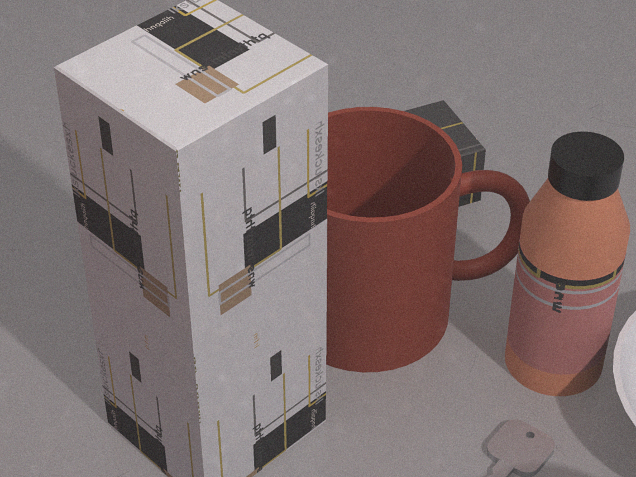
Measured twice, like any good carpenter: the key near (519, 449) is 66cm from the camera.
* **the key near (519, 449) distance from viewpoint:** 66cm.
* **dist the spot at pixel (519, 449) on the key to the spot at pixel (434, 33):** 35.3cm.
